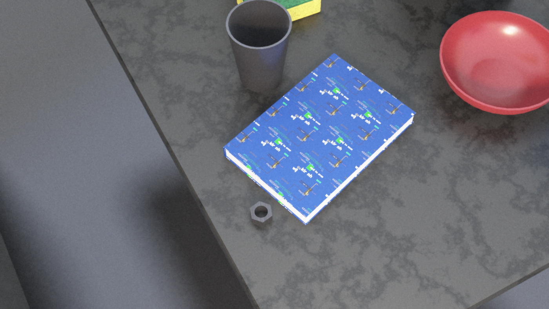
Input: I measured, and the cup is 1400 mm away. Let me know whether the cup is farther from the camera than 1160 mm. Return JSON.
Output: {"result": true}
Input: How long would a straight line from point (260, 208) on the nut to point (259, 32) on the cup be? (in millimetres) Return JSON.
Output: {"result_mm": 337}
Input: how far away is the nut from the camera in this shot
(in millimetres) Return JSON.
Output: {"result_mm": 1281}
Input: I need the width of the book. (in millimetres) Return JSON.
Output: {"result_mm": 200}
